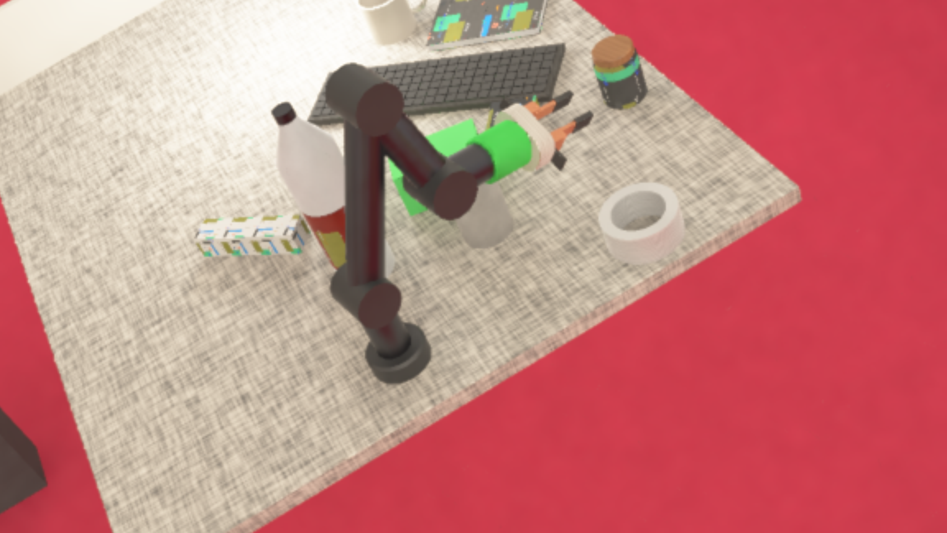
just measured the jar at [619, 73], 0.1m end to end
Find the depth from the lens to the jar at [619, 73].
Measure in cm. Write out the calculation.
True size ≈ 10.0 cm, as given
Opposite edges: (608, 36), (629, 107)
Size in pixels = sqrt((629 - 608)^2 + (107 - 36)^2) = 74 px
Focal length ≈ 1330 px
Distance from the camera = focal length * true size / size in pixels = 1330 * 10.0 / 74 = 179.7 cm
